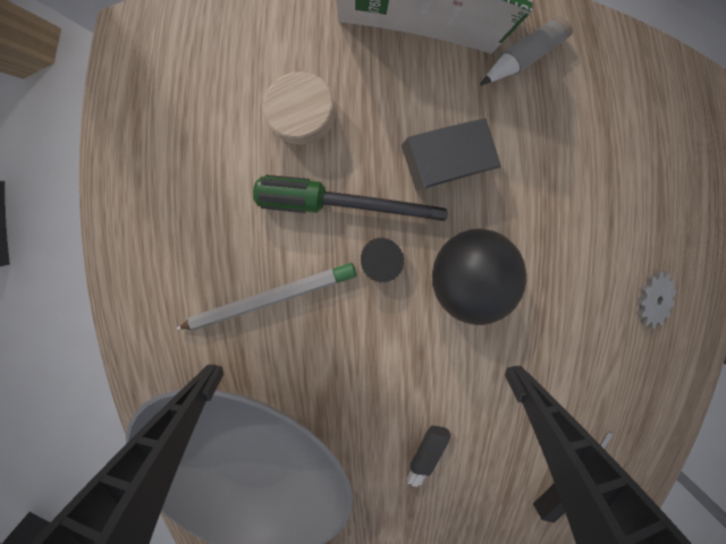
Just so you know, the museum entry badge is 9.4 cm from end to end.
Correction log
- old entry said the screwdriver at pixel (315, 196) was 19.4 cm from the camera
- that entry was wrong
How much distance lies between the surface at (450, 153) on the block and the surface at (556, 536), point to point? 44.4 cm
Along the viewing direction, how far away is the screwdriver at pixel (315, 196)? 19.5 cm
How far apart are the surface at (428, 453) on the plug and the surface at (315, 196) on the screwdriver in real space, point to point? 20.1 cm
